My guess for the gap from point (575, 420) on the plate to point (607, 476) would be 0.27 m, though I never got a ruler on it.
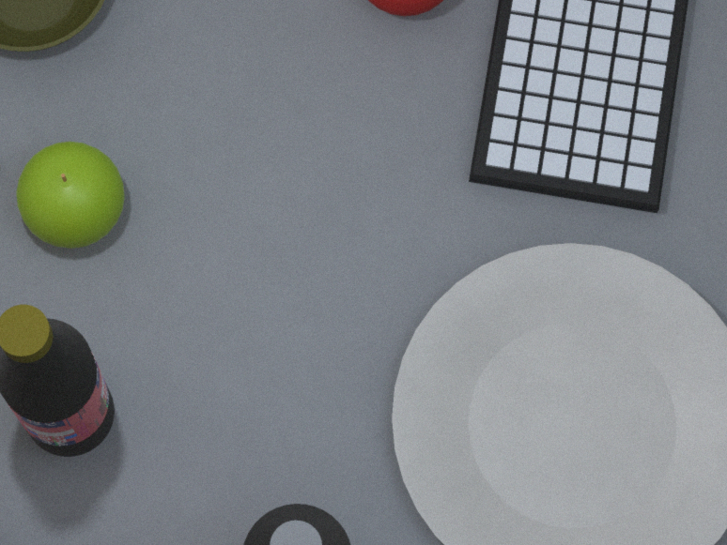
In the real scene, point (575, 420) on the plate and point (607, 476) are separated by 0.04 m, point to point.
